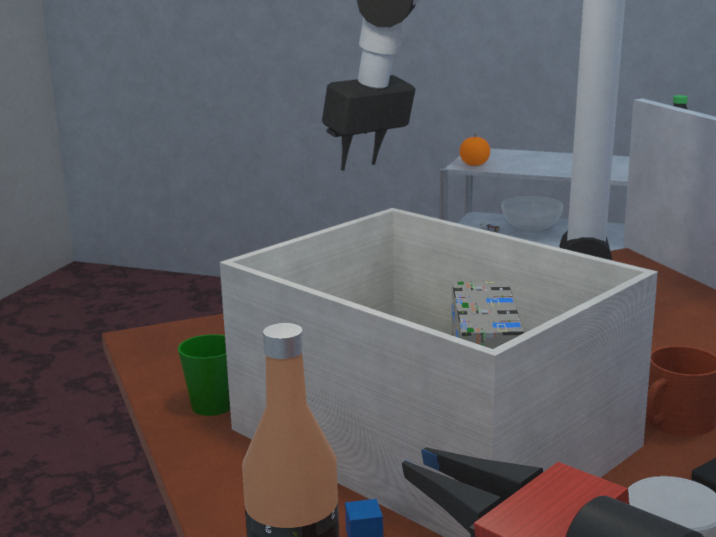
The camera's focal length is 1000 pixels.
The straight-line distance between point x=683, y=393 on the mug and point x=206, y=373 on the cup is 58.2 centimeters.
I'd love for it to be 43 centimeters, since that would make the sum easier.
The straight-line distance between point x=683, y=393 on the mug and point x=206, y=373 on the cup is 58.2 centimeters.
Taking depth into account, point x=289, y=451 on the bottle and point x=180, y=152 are 335.9 centimeters apart.
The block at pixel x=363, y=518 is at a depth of 100 centimeters.
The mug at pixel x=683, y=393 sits 118.9 centimeters from the camera.
